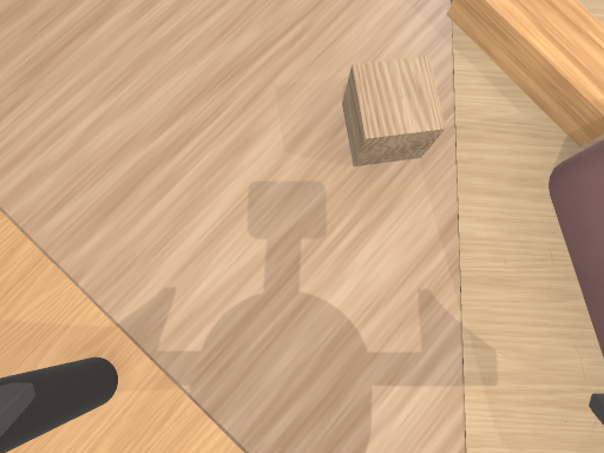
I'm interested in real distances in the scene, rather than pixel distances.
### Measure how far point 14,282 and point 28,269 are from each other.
35 millimetres

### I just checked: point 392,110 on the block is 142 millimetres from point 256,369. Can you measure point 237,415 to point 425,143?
163 millimetres

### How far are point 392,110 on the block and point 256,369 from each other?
142 millimetres

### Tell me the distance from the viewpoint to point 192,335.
212 millimetres

